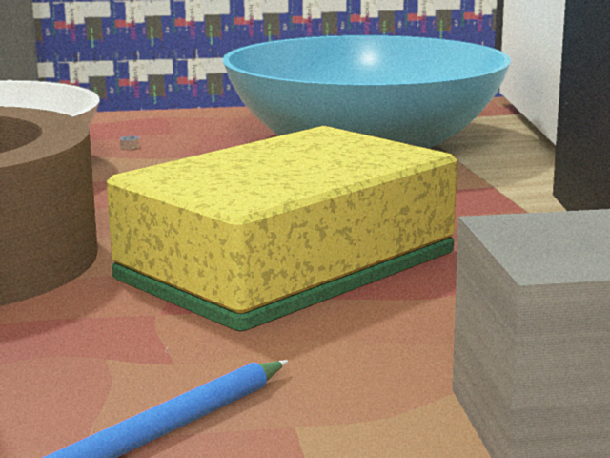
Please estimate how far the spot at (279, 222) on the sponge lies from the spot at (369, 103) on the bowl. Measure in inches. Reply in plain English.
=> Roughly 6.7 in.
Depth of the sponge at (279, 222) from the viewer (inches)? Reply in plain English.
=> Close to 14 in.
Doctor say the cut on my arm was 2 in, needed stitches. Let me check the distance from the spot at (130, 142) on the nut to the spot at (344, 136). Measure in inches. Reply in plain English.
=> approx 6.8 in
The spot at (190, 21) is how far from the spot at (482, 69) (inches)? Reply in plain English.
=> Just about 115.2 in.
